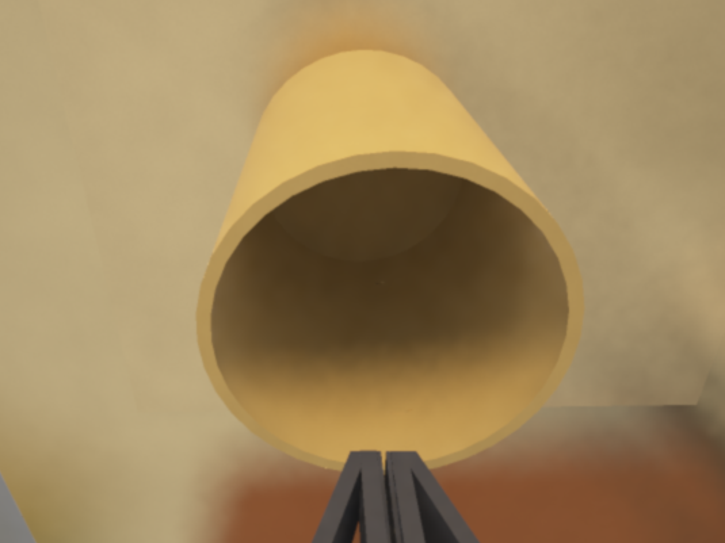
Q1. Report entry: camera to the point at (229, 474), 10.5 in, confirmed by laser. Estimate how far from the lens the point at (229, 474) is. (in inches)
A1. 10.5

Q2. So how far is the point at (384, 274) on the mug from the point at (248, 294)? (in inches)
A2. 2.5

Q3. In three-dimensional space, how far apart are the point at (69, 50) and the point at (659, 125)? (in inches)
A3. 7.2

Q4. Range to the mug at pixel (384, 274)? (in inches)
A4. 8

